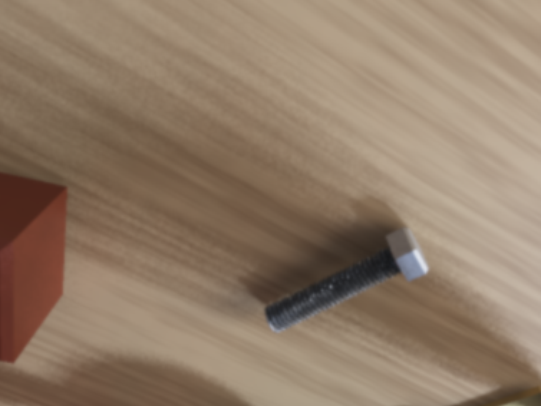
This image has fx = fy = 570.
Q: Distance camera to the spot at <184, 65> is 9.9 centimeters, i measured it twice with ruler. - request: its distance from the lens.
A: 9.9 centimeters
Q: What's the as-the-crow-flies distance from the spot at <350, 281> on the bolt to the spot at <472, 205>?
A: 2.7 centimeters
